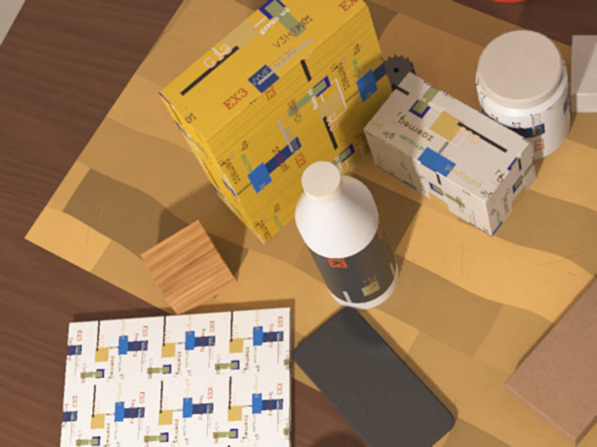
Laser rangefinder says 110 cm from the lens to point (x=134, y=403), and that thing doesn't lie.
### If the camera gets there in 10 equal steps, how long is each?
11 cm

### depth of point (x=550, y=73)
104.5 cm

